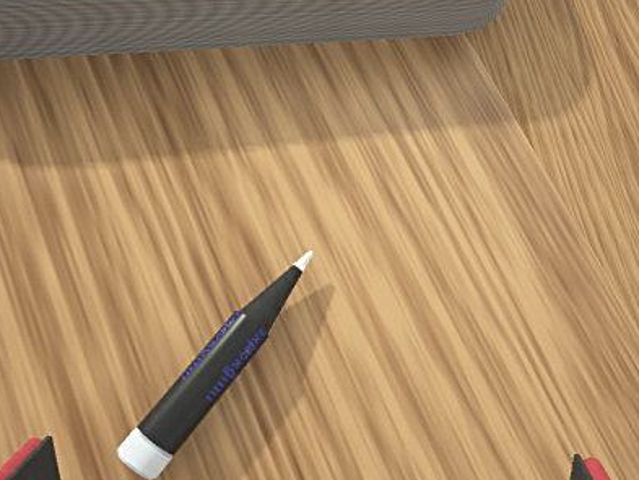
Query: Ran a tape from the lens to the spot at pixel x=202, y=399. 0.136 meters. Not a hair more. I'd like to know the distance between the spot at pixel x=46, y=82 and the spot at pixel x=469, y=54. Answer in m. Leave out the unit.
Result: 0.154
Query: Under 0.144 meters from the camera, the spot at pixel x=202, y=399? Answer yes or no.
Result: yes
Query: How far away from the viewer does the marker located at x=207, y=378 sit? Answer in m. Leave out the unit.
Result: 0.137
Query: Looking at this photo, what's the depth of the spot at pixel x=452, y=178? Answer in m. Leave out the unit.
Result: 0.181
